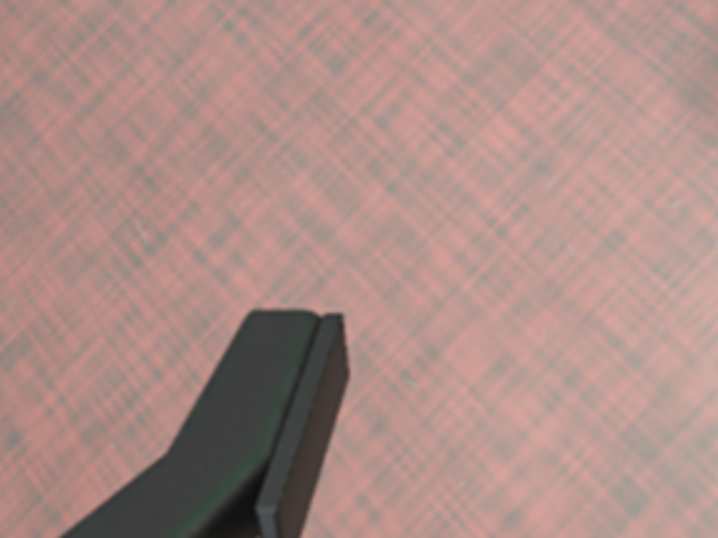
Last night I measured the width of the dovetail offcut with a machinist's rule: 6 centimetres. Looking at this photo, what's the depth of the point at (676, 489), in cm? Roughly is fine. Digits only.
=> 38
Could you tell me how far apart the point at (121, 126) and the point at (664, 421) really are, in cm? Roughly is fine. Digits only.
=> 24
